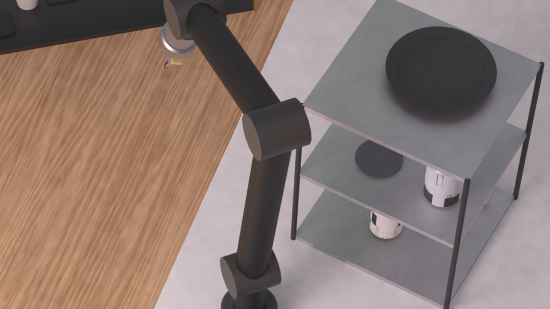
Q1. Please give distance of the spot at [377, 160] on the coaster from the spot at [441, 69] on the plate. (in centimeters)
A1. 24

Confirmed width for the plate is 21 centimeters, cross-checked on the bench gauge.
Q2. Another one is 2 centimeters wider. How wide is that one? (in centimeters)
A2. 23

